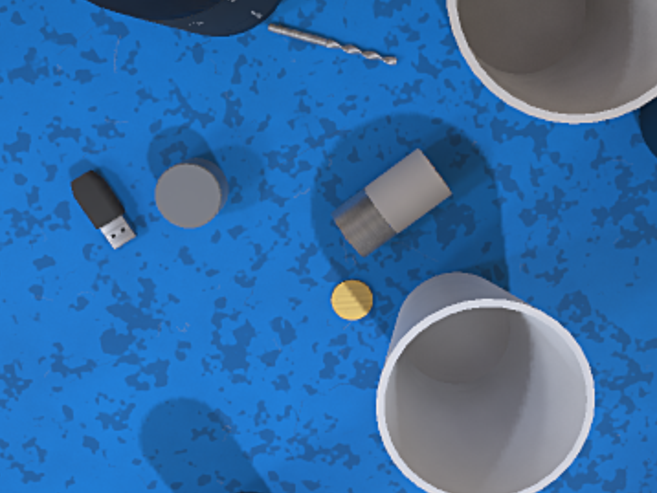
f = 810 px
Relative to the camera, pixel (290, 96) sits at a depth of 37.4 cm.
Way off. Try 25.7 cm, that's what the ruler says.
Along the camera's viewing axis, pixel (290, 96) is 25.7 cm out.
